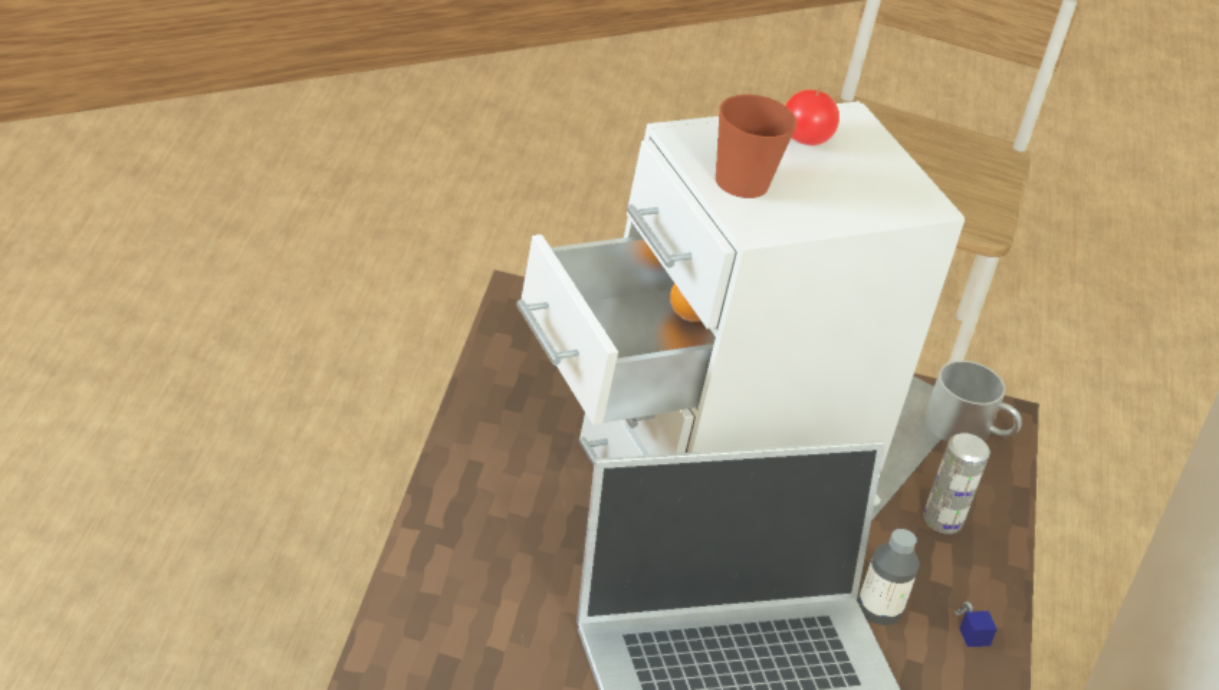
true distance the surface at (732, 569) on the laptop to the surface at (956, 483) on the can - 34 cm
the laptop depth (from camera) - 248 cm
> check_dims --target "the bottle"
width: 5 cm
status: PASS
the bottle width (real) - 5 cm
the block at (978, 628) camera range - 232 cm
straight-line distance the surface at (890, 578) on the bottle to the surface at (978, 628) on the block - 12 cm
